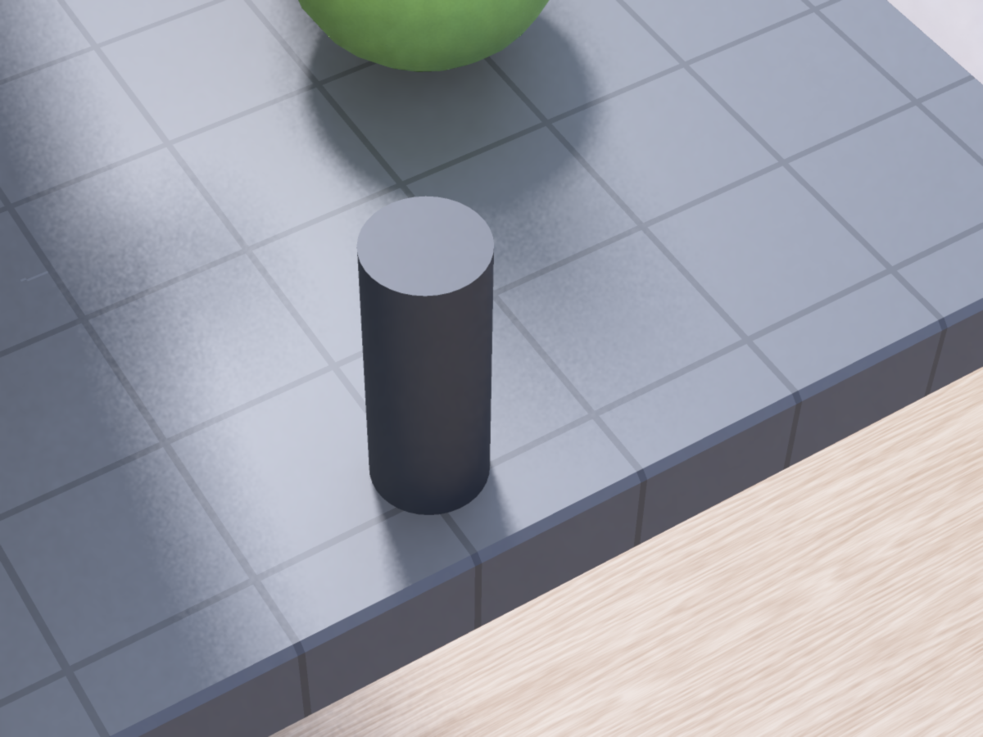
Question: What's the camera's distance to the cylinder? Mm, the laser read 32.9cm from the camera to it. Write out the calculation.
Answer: Distance from the camera = 32.9 cm (as stated)
There's nothing to calculate: the depth is 32.9 cm.
